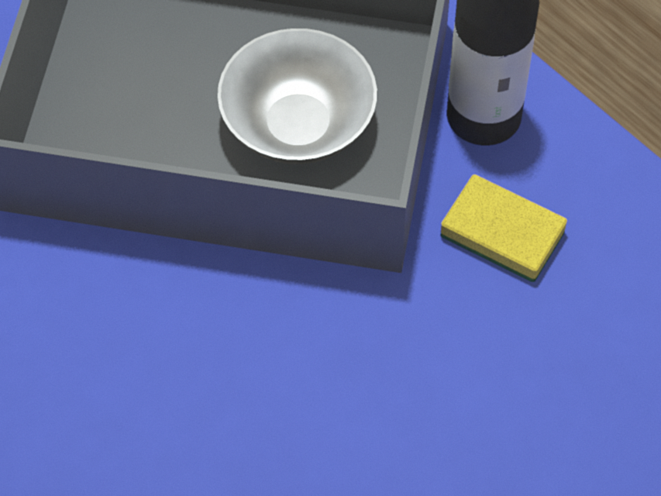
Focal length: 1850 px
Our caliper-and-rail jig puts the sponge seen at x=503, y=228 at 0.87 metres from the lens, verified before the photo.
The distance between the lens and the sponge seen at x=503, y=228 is 0.87 metres.
